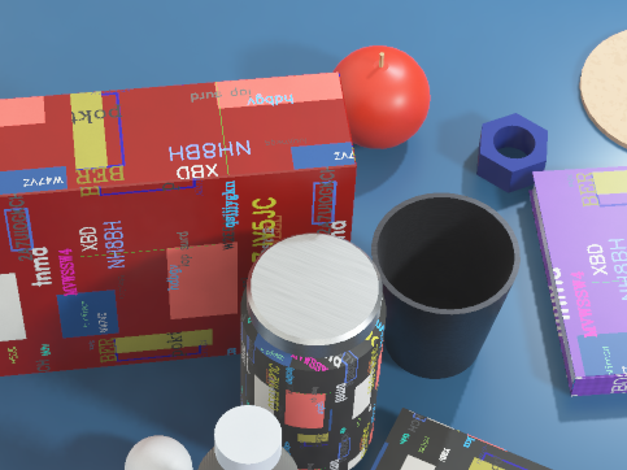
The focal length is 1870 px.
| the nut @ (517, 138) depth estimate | 111 cm |
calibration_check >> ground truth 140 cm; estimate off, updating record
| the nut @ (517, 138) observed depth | 140 cm |
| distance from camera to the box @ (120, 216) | 115 cm |
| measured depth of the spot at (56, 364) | 127 cm |
